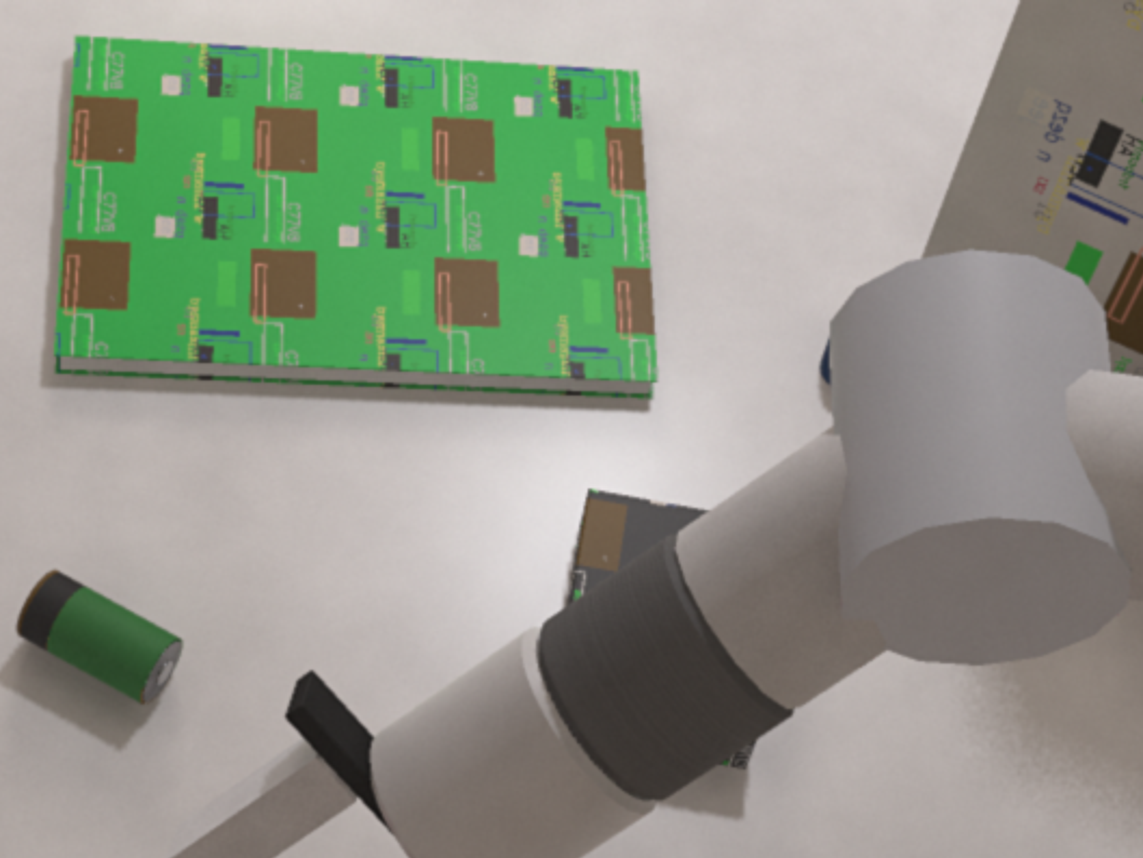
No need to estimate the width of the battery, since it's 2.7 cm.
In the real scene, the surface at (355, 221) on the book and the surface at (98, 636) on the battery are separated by 22.9 cm, point to point.
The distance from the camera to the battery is 98.9 cm.
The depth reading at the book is 111.7 cm.
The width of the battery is 2.7 cm.
